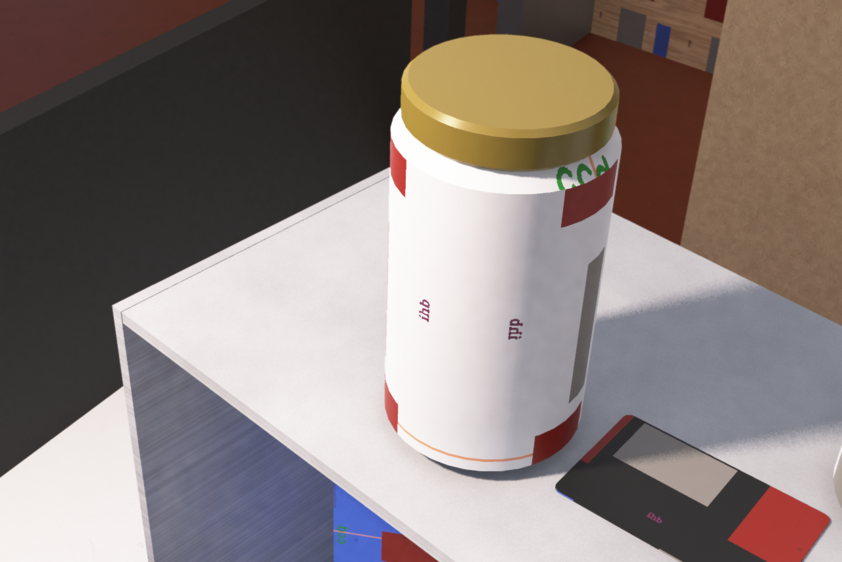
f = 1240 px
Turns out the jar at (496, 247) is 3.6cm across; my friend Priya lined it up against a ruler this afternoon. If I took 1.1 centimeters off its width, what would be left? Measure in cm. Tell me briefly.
That would be 2.5 centimeters.

